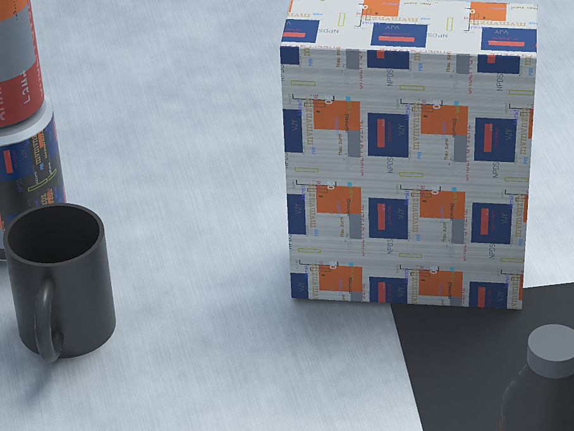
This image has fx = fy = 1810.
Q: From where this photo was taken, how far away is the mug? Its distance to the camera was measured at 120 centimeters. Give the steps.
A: Distance ≈ 120.0 cm (from the question)
So the depth is 120.0 cm.
